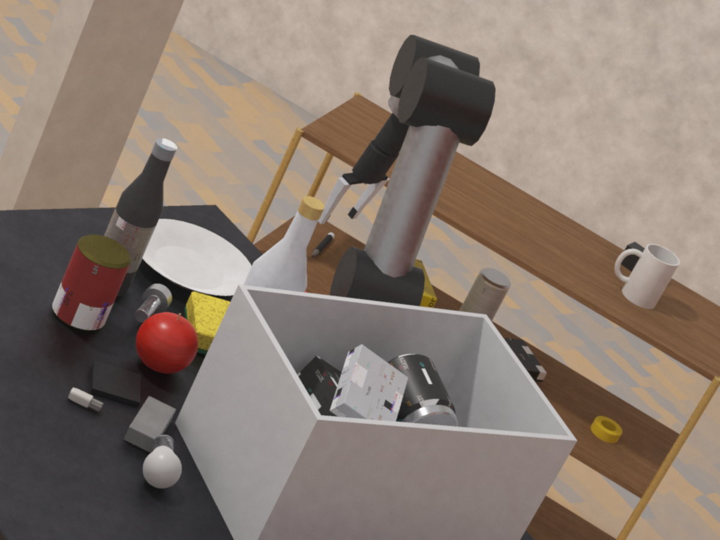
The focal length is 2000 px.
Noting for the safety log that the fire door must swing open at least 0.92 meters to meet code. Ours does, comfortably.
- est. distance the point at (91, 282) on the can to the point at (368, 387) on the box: 0.4 meters
